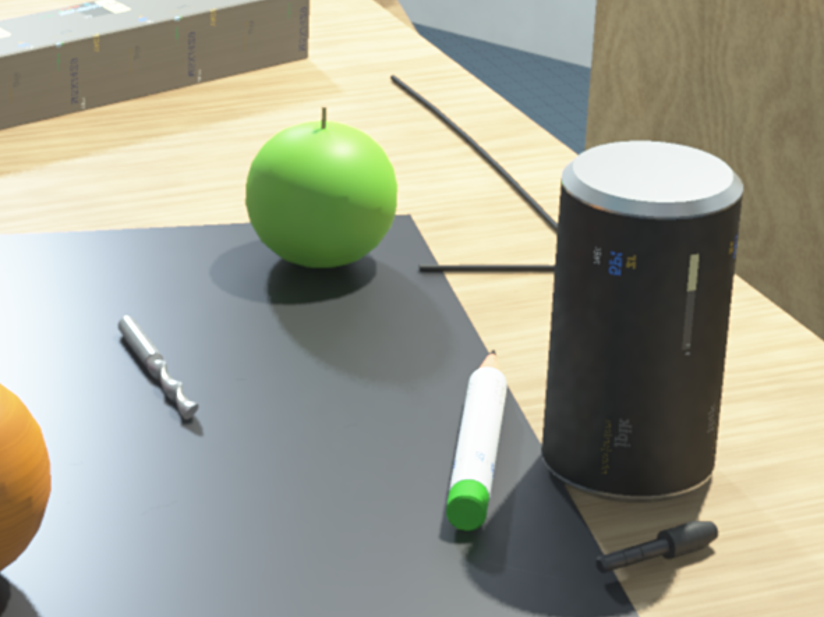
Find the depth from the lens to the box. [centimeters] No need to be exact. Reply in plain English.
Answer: Close to 145 cm.
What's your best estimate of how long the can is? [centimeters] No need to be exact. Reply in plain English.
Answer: Looks like 13 cm.
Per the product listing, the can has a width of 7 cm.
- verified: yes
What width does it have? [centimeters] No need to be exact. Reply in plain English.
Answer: 7 cm wide.
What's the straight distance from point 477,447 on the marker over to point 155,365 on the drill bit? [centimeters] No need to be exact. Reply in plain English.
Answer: I get 16 cm.
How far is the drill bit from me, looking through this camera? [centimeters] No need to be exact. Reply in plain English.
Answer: That's 128 cm.
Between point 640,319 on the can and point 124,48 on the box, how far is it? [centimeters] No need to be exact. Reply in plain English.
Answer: I get 50 cm.
